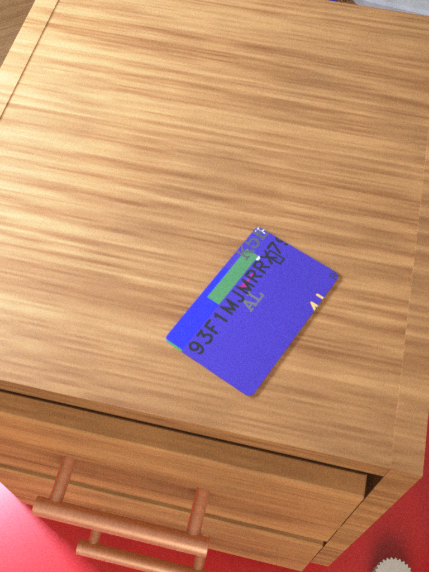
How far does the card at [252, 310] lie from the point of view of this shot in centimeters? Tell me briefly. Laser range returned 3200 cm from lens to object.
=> I think there's been a mix-up: it looks like 37.4 cm, not 3200 cm.
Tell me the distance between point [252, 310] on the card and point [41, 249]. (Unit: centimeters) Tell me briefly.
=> About 12.1 cm apart.
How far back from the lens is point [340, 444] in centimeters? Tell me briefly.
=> About 34 cm.
